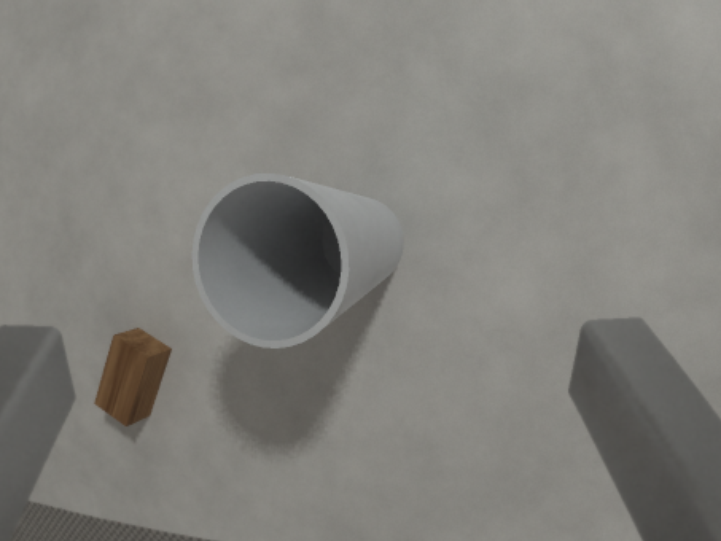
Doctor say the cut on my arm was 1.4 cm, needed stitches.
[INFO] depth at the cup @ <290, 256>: 33 cm
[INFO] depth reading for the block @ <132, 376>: 39 cm
